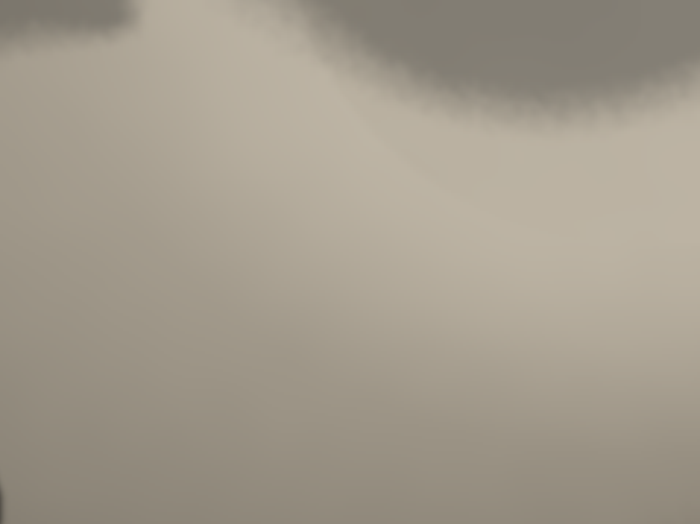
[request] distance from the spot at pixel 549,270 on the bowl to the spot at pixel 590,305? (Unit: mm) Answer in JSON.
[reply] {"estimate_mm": 7}
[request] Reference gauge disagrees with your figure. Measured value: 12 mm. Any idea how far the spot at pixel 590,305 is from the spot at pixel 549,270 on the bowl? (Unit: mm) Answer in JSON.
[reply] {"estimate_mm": 12}
